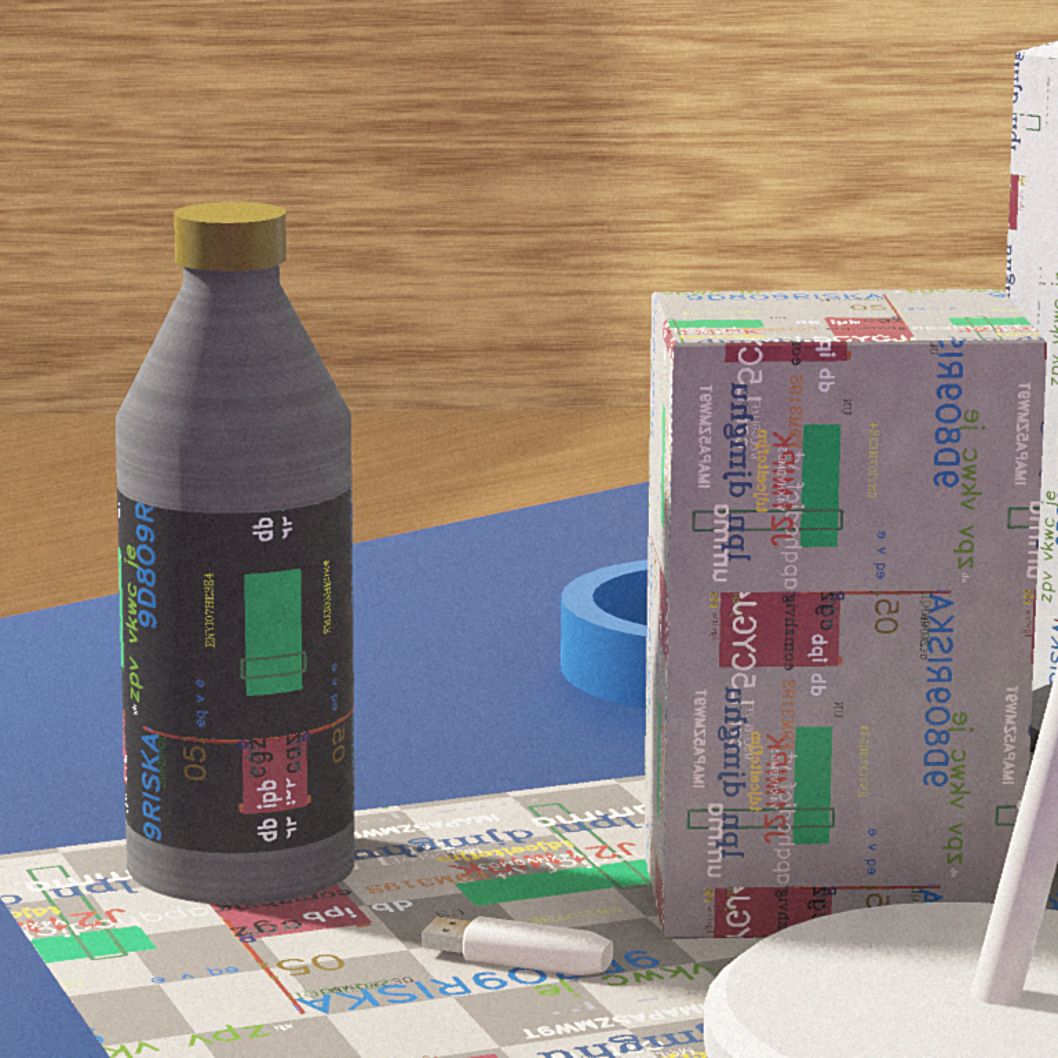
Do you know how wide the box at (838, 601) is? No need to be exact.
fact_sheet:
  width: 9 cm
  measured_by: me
9 cm
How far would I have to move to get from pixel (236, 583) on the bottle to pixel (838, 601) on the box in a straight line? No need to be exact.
Approx. 14 cm
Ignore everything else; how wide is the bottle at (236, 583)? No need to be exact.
Approx. 5 cm
